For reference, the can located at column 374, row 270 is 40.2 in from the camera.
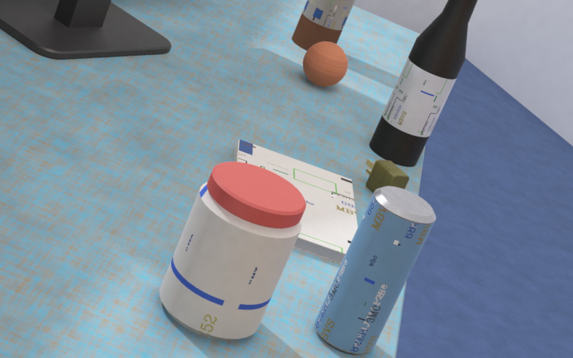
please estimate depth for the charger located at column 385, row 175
about 54 in
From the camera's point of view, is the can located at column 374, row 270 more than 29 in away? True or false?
true
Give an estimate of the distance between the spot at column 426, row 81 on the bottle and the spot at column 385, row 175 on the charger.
about 5.8 in
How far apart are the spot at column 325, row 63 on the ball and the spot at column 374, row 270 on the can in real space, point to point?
about 24.8 in
